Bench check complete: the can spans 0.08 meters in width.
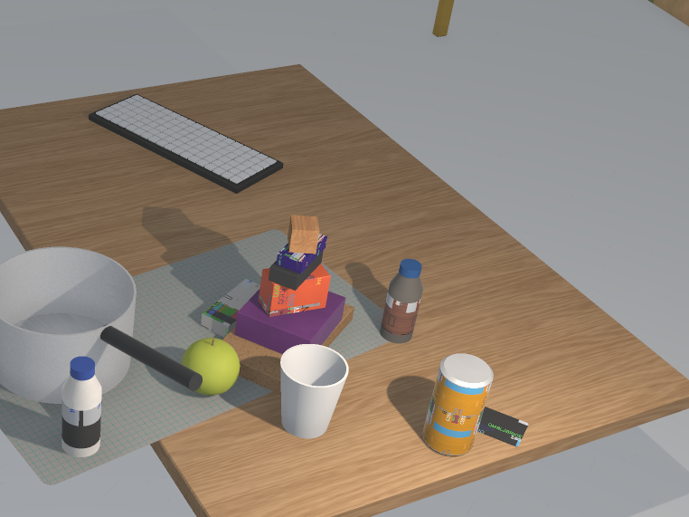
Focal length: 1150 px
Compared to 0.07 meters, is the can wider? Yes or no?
Yes.
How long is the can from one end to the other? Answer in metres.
The span of the can along its longest direction is 0.16 meters.
